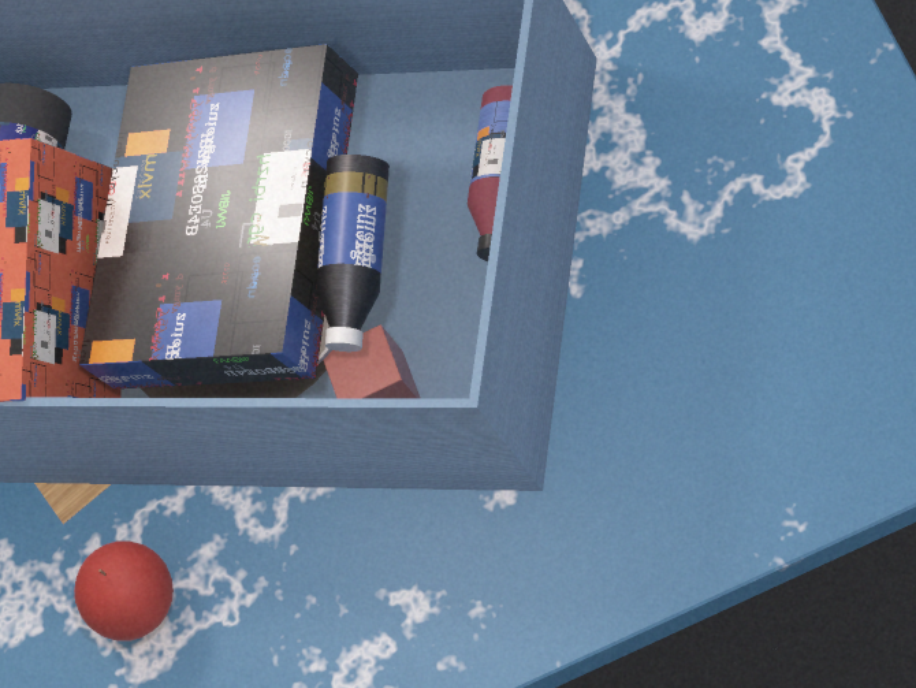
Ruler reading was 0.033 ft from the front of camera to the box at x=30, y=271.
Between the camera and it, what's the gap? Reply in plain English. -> I think there's been a mix-up: it looks like 8.4 ft, not 0.033 ft.
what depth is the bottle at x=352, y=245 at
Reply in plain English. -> Looks like 8.2 ft.
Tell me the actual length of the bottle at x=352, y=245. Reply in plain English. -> Somewhere around 0.5 ft.
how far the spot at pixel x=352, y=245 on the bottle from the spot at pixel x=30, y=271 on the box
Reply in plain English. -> It's about 0.9 ft.
